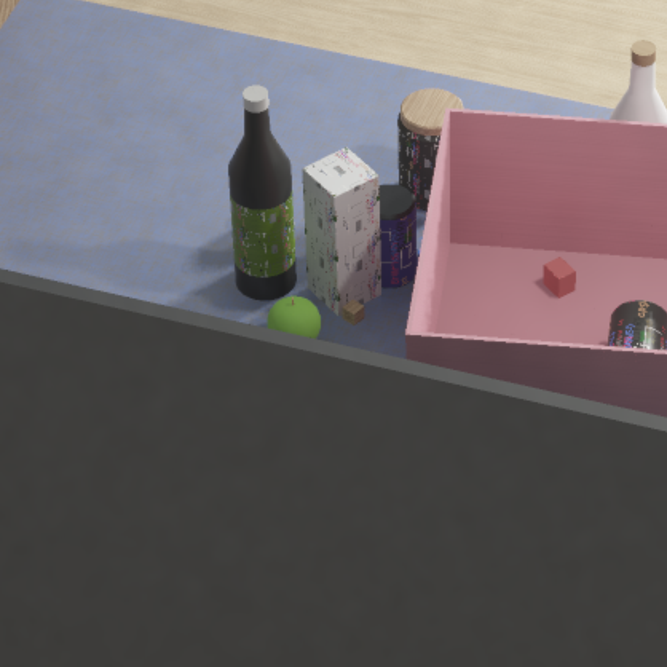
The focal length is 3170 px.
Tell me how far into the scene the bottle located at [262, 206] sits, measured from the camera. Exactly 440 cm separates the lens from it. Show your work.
Depth ≈ 440.0 cm (as stated)
Answer: 440.0 cm
